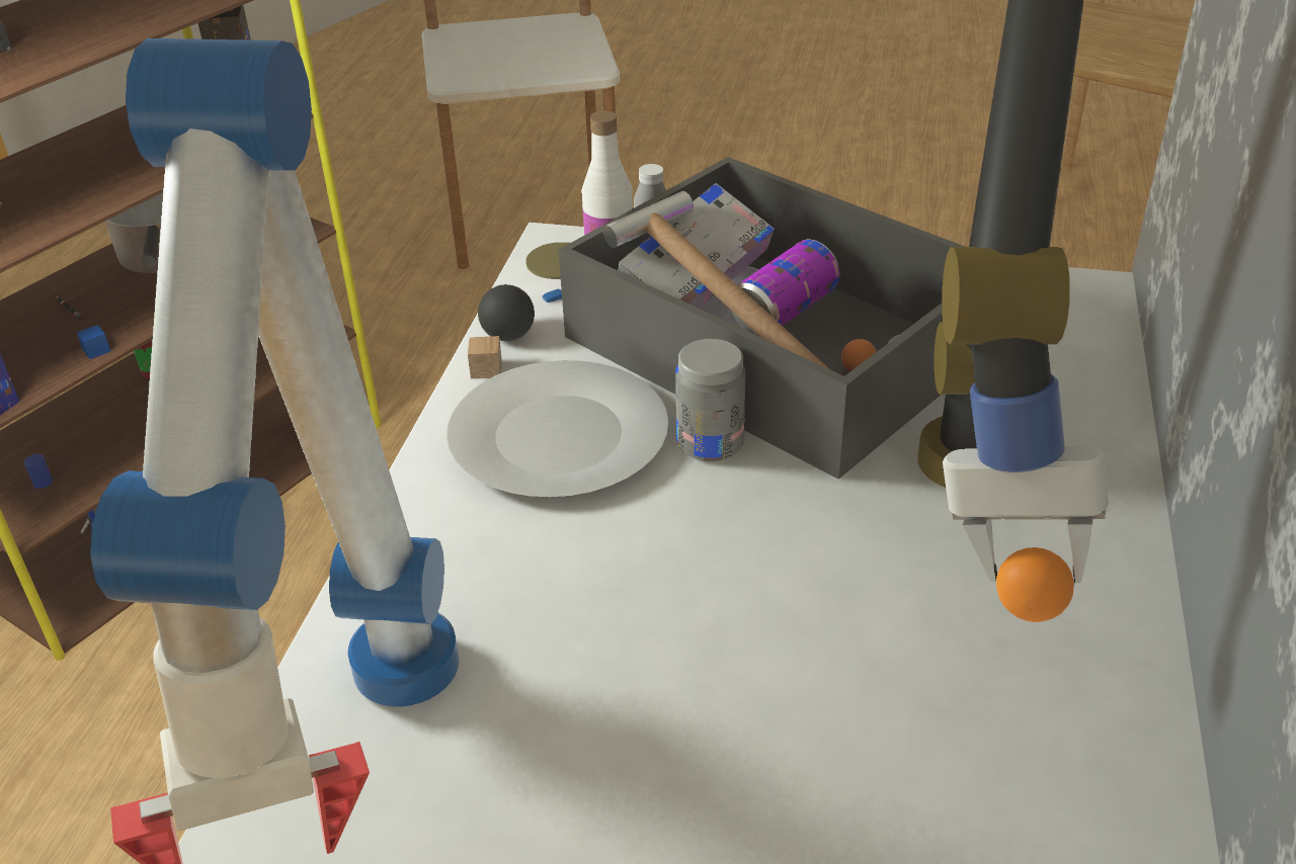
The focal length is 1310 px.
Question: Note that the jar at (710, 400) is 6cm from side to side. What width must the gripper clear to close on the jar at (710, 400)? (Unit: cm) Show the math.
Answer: True span ≈ 6.0 cm (from the question)
So the width is 6.0 cm.
